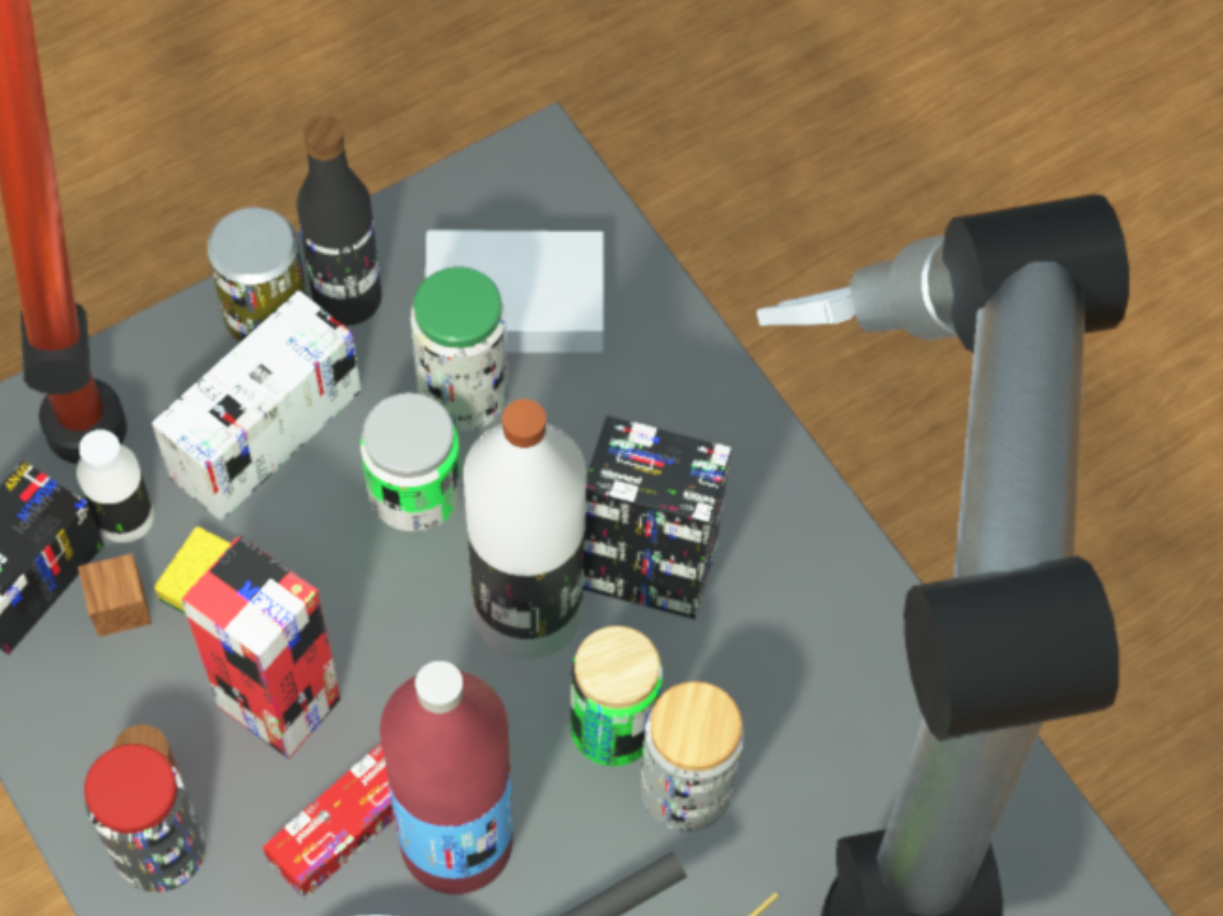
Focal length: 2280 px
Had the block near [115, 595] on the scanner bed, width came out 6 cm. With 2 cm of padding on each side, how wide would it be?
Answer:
Going by the figure you gave, it's 10 cm.
